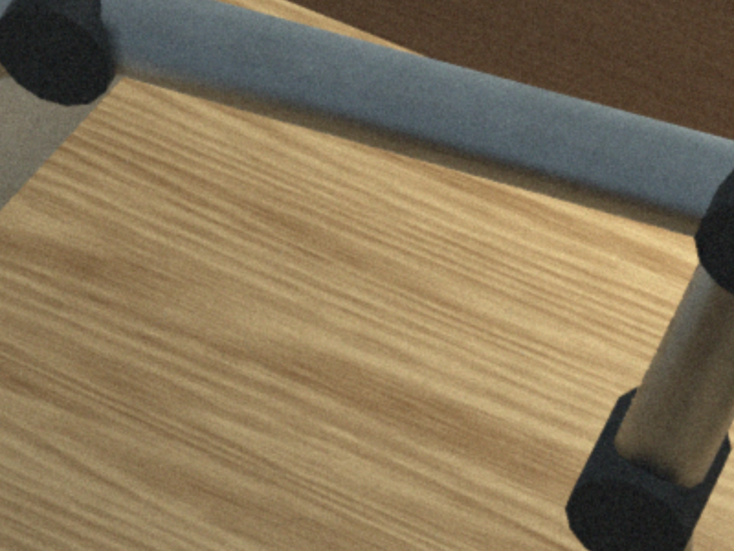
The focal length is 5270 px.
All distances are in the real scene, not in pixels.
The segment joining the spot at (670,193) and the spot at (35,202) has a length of 0.55 m.
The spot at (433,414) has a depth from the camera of 2.65 m.
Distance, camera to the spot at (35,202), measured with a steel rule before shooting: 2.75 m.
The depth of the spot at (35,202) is 2.75 m.
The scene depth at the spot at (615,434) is 2.42 m.
